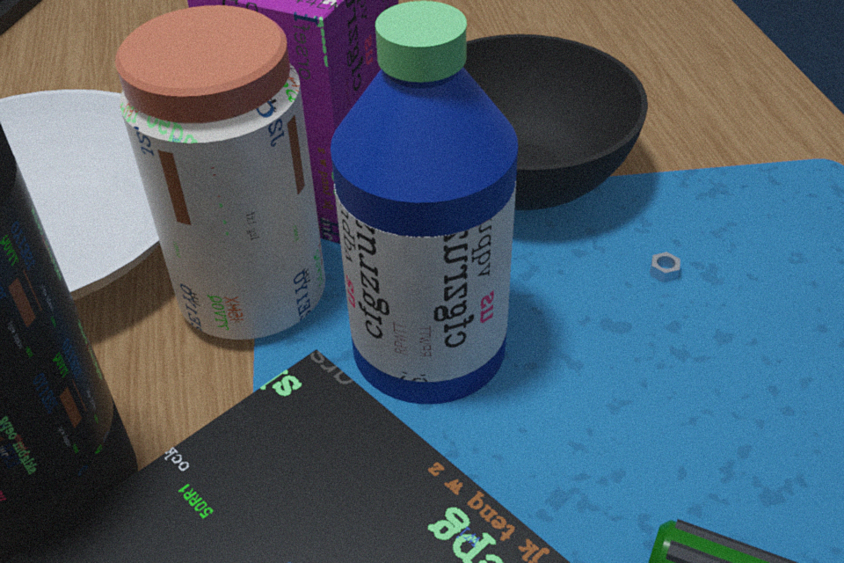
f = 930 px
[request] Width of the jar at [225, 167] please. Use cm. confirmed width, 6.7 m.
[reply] It looks closer to 6.7 centimeters, so I'd double-check that 6.7 m.
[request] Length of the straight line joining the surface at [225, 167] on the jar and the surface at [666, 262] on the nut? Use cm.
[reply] 21.8 centimeters
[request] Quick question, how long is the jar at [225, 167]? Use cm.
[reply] 14.1 centimeters
